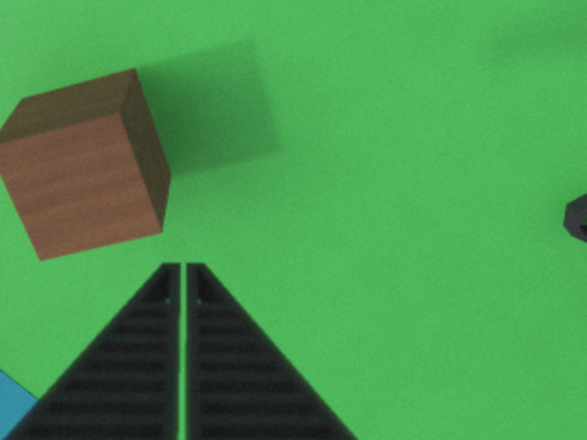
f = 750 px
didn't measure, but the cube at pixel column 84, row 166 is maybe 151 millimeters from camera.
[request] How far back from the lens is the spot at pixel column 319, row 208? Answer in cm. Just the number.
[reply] 23
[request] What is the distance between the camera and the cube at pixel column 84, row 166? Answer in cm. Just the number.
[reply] 17.9
